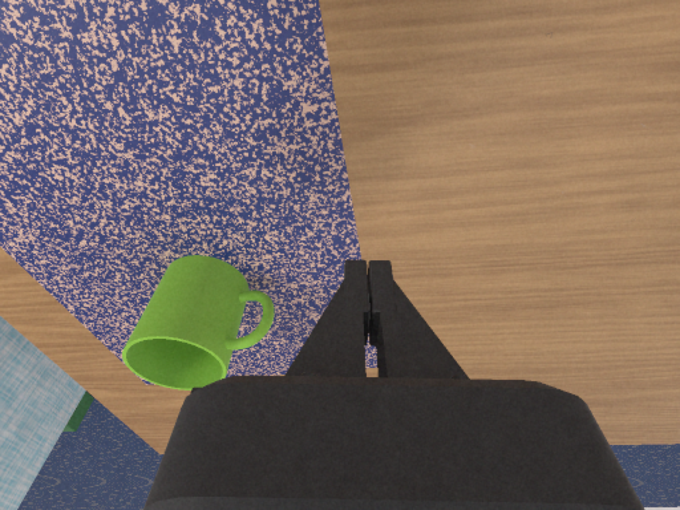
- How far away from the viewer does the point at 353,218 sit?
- It's roughly 11.8 inches from the lens.
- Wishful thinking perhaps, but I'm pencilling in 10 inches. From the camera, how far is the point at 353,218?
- 11.8 inches or so.
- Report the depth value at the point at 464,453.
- Somewhere near 2.4 inches.
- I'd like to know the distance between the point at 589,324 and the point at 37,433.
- They're about 37.6 inches apart.
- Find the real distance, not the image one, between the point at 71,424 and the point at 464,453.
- Just about 106.7 inches.
